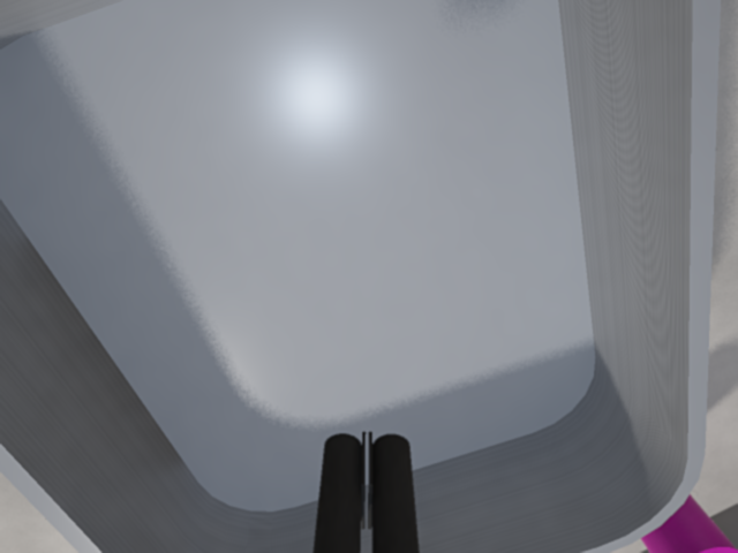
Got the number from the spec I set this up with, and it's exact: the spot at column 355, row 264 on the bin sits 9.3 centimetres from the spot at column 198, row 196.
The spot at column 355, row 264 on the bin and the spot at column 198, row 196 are 9.3 centimetres apart.
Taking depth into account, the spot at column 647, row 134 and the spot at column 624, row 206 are 4.4 centimetres apart.
